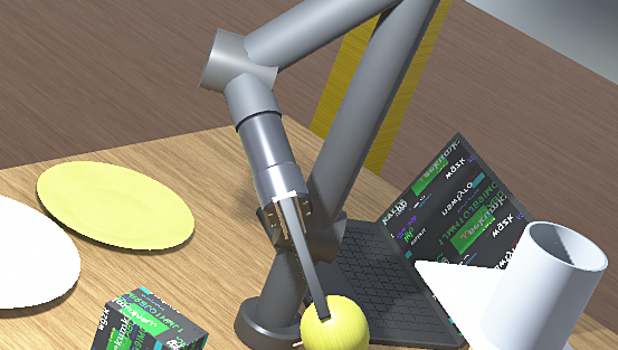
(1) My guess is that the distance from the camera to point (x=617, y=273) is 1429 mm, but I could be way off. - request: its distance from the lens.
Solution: ~3906 mm.
